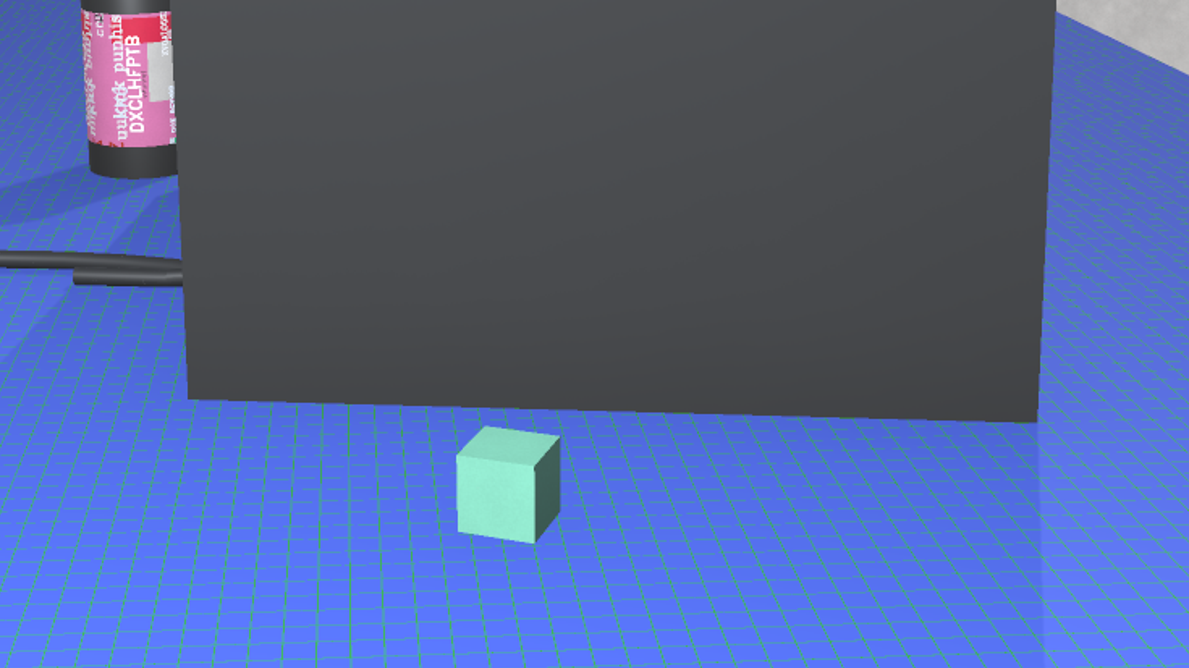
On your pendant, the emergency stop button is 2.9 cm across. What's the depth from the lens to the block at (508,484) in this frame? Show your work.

Real size ≈ 2.8 cm
Edge pixels: (456, 484), (558, 484)
Size in pixels = 558 − 456 = 102 px
Focal length ≈ 1970 px
Depth = focal length × real size / size in pixels = 1970 × 2.8 / 102 = 54.1 cm
